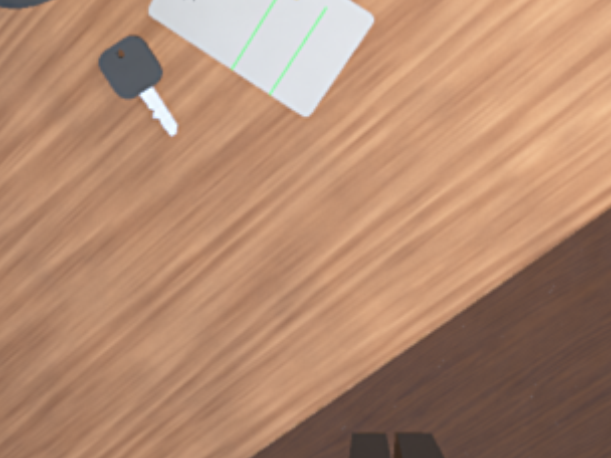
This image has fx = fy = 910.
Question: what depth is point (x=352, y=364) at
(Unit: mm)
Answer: 447

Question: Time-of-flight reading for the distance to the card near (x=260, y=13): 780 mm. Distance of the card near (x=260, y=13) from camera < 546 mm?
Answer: no

